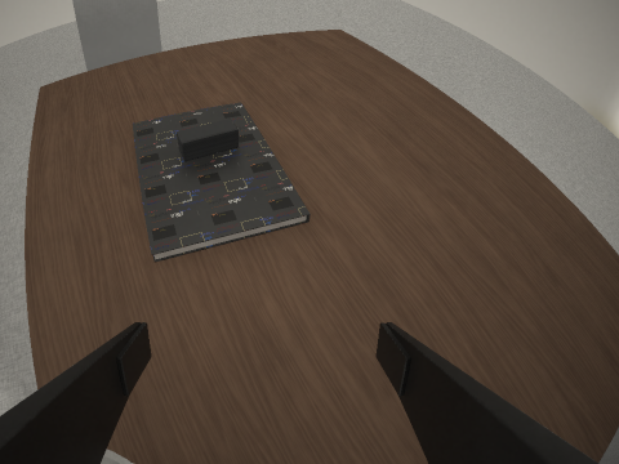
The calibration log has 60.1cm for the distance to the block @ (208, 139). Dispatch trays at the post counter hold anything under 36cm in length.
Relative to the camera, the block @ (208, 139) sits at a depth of 60.1cm.
